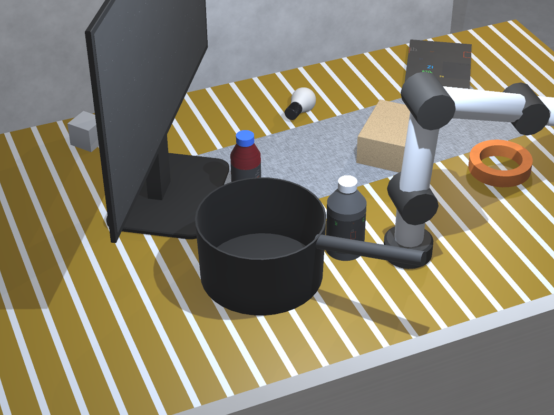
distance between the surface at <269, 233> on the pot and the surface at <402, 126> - 0.34 m.
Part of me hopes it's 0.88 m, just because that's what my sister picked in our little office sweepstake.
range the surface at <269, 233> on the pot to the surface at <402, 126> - 0.34 m.
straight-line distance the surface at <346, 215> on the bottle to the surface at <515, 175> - 0.37 m.
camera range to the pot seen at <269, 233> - 1.89 m.
